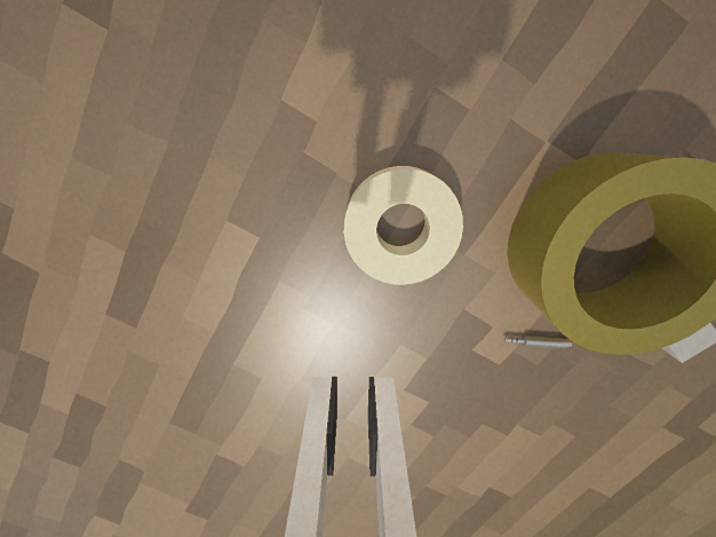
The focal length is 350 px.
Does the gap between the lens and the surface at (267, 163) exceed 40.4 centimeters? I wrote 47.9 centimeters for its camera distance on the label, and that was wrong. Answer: No
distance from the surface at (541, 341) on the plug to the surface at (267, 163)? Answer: Roughly 22.3 centimeters.
